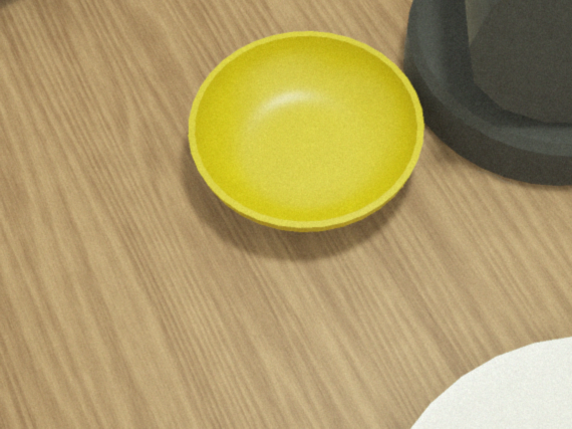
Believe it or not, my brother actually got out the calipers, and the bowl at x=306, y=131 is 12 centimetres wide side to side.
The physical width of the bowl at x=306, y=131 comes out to 12 centimetres.
